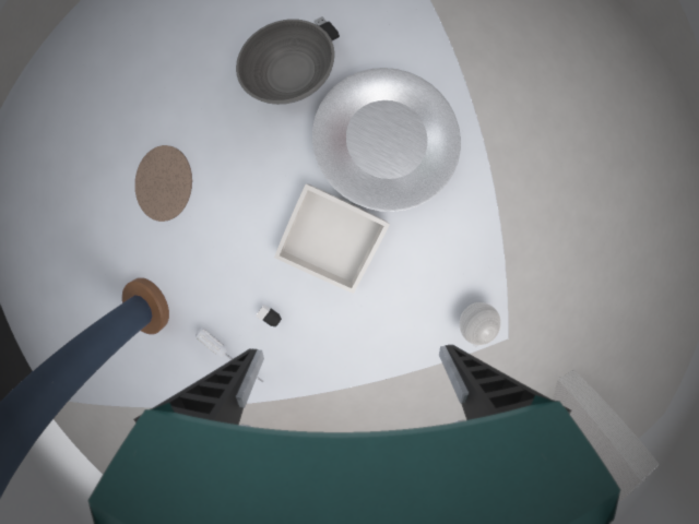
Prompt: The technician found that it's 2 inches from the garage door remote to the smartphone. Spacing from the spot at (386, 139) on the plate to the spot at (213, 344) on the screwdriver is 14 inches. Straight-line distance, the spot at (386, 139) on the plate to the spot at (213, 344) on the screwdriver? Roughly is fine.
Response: 14 inches

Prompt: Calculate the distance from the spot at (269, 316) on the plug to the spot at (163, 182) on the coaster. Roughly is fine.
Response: 9 inches

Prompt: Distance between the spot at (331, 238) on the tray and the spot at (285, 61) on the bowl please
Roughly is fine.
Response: 9 inches

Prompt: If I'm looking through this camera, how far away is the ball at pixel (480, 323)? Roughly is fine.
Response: 12 inches

